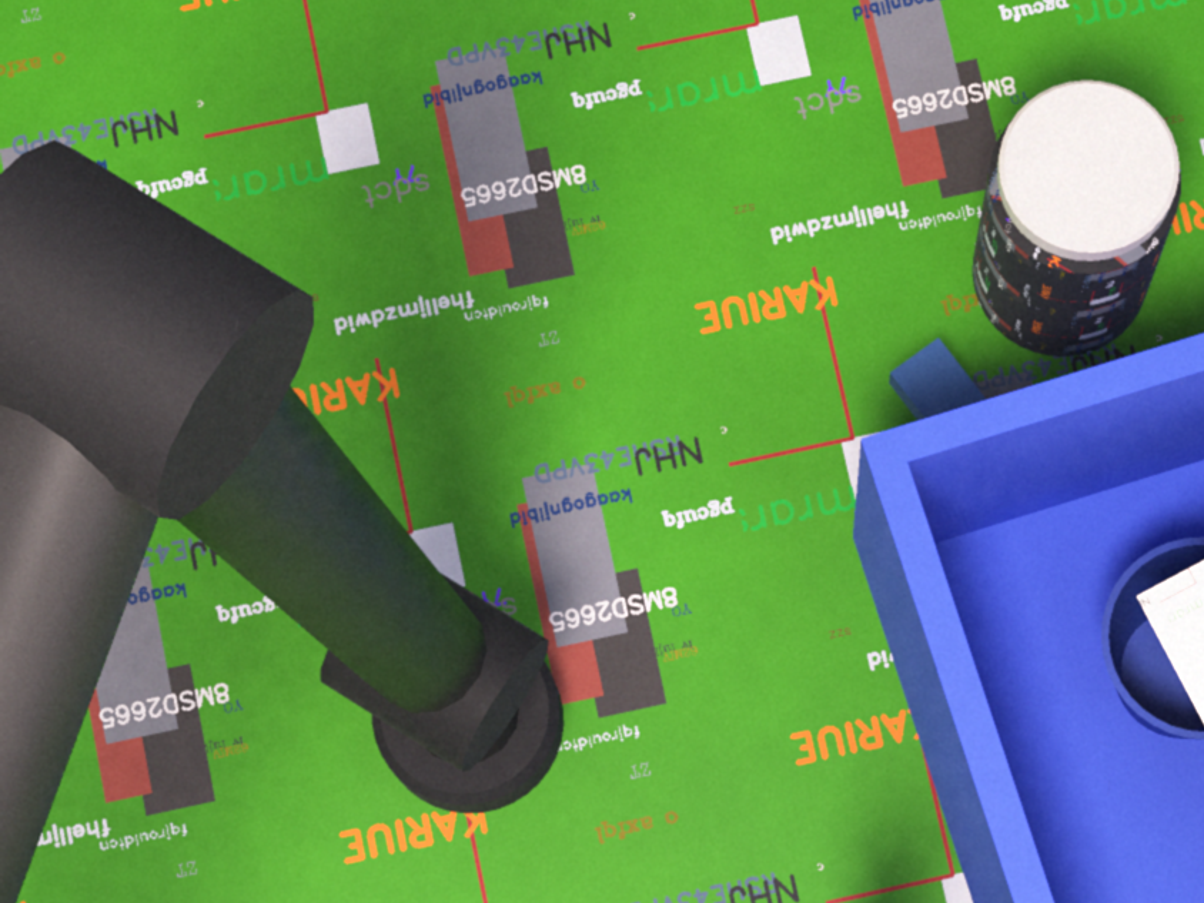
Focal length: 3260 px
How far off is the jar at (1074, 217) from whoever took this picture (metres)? about 1.26 m
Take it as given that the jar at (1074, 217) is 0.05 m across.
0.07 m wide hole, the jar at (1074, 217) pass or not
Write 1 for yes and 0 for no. 1
